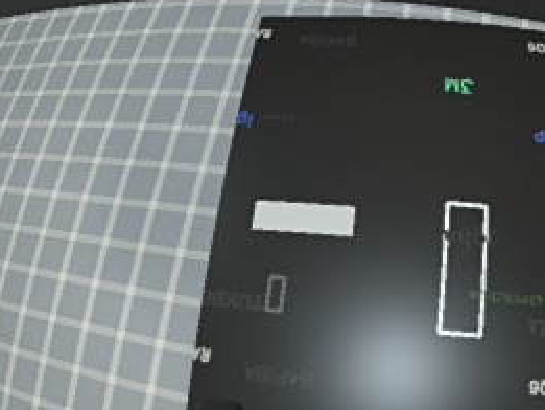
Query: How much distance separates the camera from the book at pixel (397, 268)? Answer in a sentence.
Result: That's 16.6 centimetres.
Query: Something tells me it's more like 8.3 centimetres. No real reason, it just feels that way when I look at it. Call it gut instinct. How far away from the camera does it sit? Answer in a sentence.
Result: Its depth is about 16.6 centimetres.
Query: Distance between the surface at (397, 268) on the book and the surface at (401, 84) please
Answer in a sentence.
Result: It comes to 7.2 centimetres.
